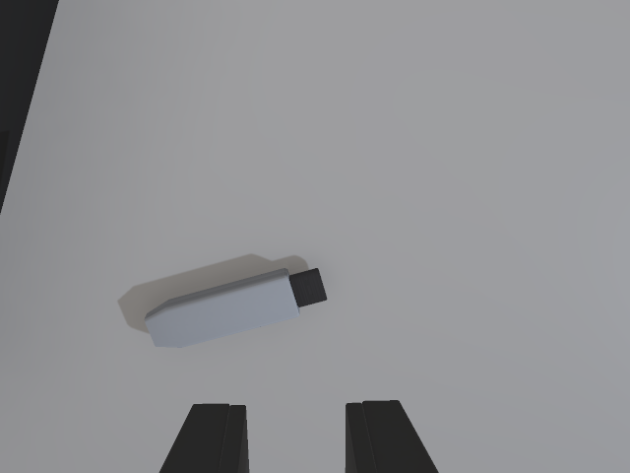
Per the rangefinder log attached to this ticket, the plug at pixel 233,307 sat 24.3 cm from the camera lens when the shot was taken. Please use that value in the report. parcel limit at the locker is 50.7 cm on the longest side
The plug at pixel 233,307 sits 24.3 cm from the camera.
